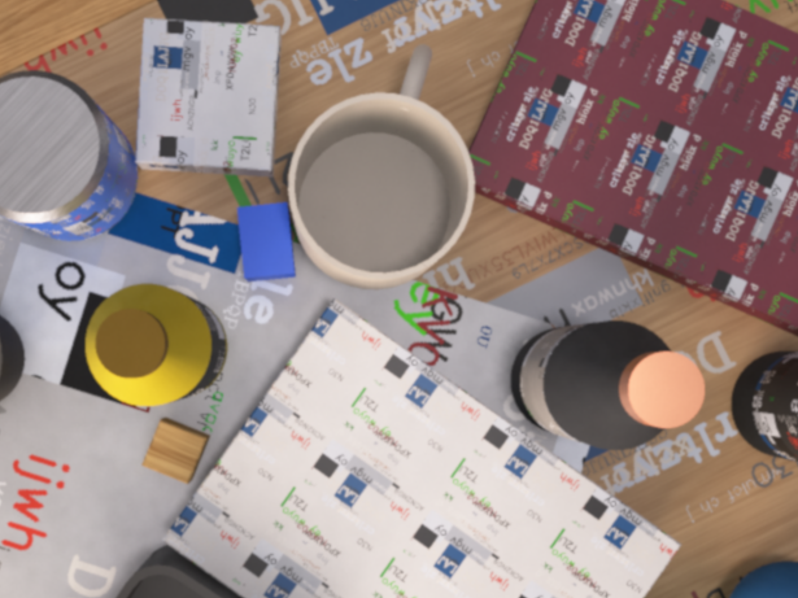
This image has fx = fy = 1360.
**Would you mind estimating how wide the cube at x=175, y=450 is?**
Roughly 0.028m.

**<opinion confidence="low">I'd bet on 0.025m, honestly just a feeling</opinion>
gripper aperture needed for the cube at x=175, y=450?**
Roughly 0.028m.

